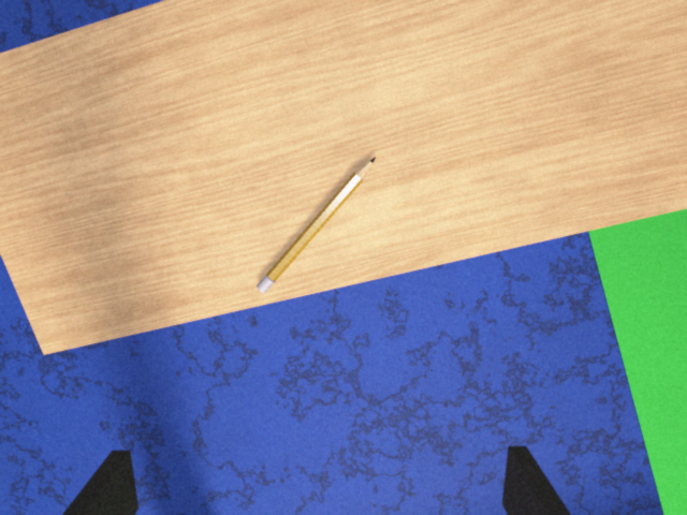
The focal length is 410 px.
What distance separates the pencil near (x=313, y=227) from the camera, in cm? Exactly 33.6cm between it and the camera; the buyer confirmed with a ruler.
33.6cm
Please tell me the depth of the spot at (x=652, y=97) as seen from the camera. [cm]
approx. 30.9cm
